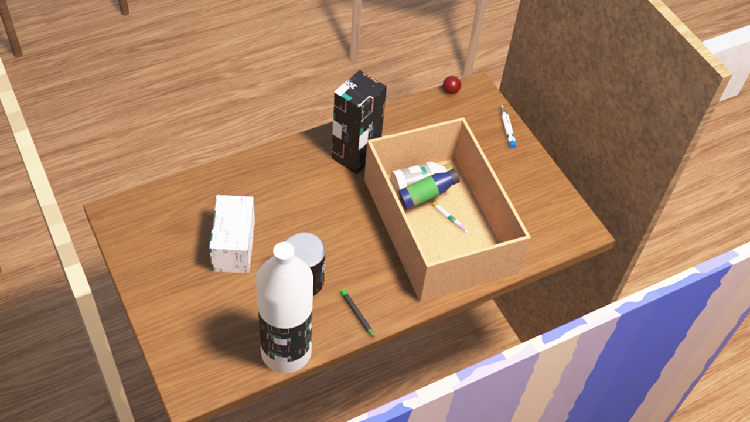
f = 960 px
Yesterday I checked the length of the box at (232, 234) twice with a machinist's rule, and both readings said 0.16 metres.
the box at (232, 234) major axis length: 0.16 metres.
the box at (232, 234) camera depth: 1.99 metres.
